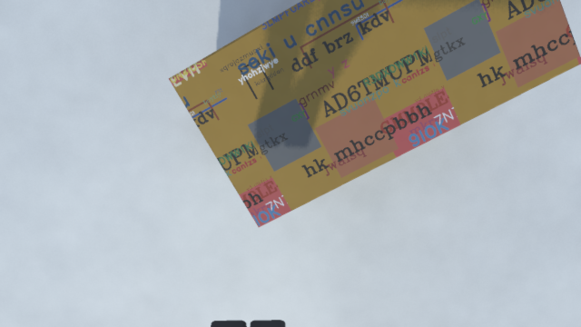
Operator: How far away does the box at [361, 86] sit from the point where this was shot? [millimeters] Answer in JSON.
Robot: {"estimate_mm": 161}
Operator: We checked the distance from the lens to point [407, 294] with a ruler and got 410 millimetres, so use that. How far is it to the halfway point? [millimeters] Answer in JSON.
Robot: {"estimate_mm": 205}
